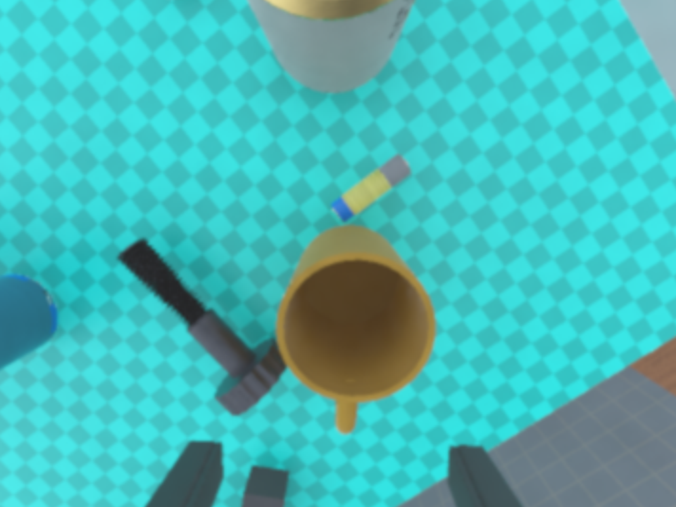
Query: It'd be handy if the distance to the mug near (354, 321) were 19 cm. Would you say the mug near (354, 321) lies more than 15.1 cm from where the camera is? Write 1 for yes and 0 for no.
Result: 1
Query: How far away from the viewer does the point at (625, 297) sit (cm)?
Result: 24.3 cm
